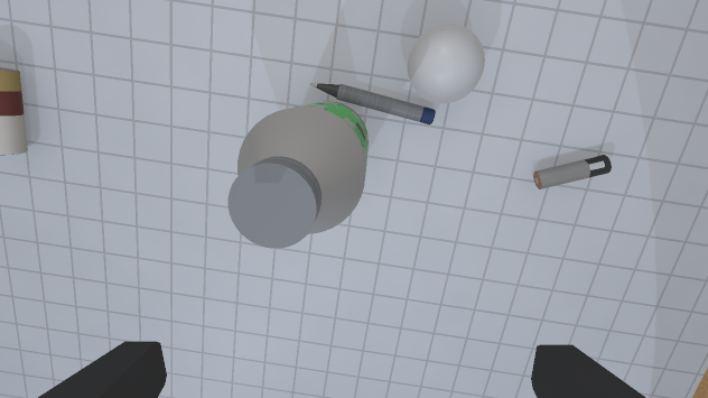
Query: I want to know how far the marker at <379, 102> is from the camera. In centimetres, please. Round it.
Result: 26 centimetres
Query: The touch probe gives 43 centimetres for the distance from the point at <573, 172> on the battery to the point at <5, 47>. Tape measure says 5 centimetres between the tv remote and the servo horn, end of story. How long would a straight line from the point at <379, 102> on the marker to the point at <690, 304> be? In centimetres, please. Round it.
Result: 31 centimetres
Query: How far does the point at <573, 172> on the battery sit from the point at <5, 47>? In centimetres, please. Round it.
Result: 43 centimetres
